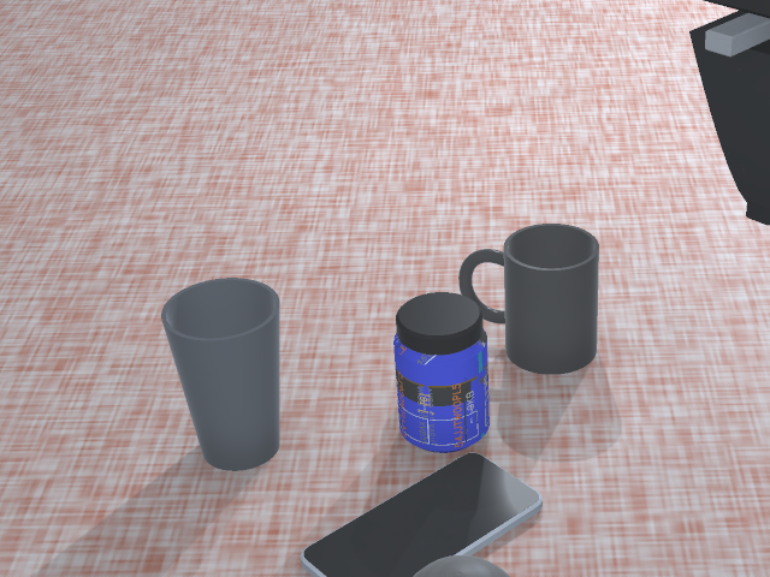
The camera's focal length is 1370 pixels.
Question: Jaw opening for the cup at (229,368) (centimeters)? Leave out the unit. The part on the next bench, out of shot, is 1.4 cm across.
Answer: 6.3

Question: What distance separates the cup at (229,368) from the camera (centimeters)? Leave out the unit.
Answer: 85.1

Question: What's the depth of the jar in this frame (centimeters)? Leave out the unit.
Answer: 87.1

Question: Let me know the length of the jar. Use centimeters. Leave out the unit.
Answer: 10.5

